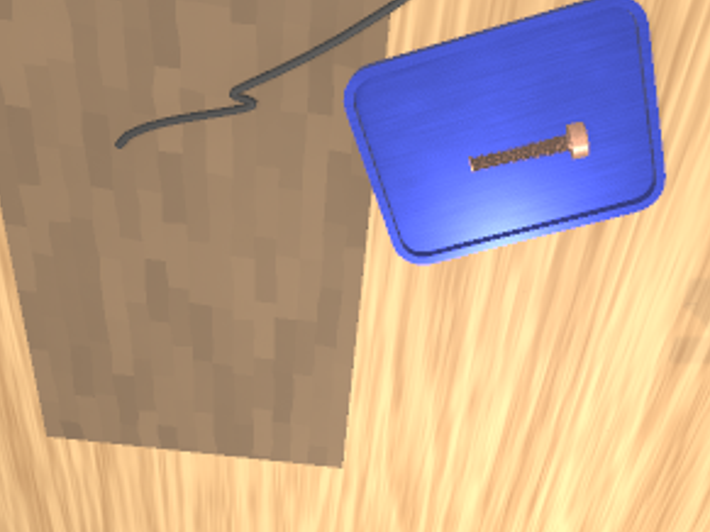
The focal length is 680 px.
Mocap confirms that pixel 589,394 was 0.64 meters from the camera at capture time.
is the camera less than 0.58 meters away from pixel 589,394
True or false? false
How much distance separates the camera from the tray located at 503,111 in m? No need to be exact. about 0.52 meters
